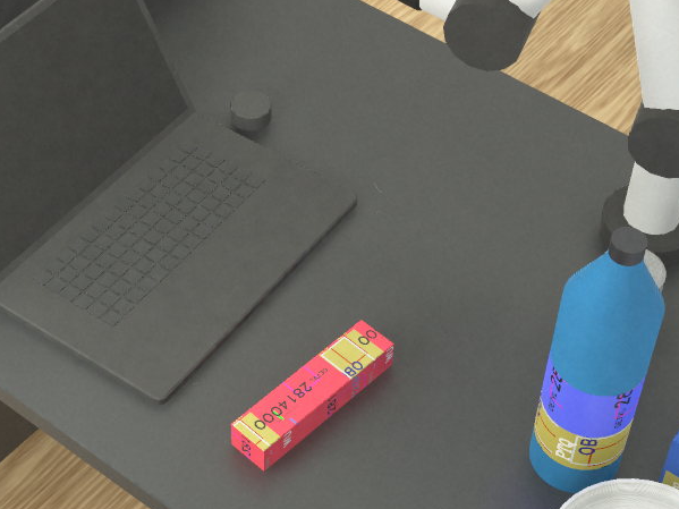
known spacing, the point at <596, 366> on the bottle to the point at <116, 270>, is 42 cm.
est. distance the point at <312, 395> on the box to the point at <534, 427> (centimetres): 16
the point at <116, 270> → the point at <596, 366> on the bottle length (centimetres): 42
